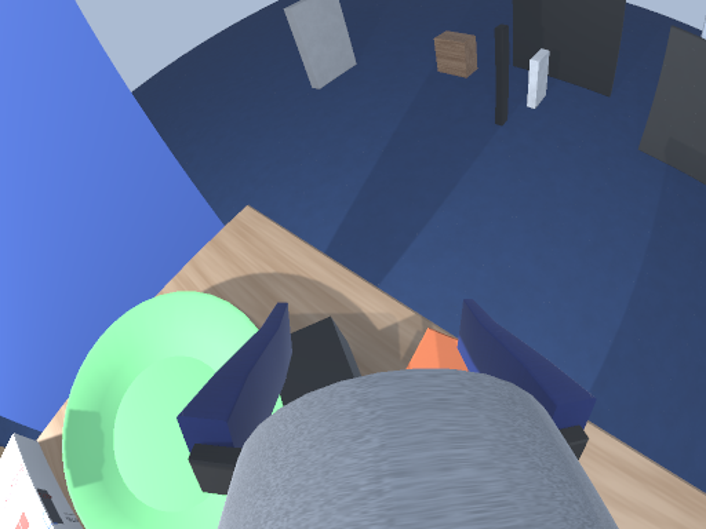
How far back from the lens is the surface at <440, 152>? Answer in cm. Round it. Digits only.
146
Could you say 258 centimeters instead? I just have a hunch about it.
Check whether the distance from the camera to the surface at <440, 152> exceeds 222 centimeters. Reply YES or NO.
NO
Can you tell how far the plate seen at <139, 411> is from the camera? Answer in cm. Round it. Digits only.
22
